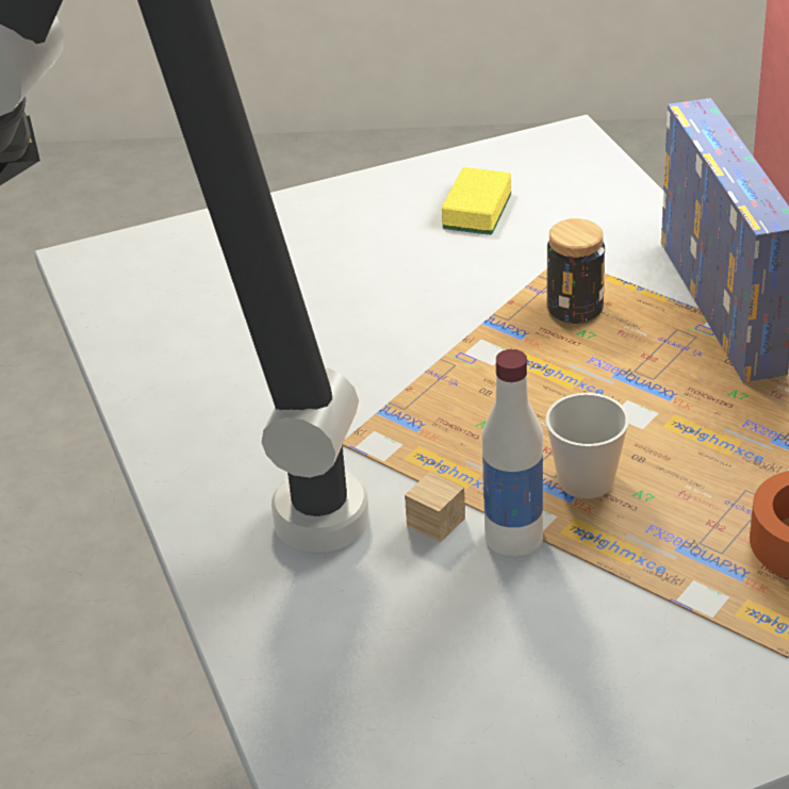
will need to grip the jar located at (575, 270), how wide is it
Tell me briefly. I'd put it at 0.07 metres.
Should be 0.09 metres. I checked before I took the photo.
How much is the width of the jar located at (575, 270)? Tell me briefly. 0.09 metres wide.
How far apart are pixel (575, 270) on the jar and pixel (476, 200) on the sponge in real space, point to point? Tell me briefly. It comes to 0.36 metres.
